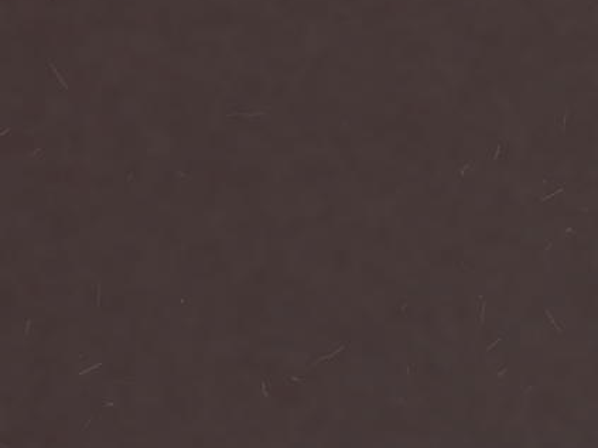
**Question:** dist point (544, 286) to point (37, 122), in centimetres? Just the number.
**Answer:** 8.5

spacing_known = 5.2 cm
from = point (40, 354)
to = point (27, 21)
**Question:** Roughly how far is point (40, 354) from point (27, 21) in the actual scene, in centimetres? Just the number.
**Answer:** 5.2

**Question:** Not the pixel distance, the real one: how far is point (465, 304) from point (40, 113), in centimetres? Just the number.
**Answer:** 8.1

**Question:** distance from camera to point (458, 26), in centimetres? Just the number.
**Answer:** 75.3

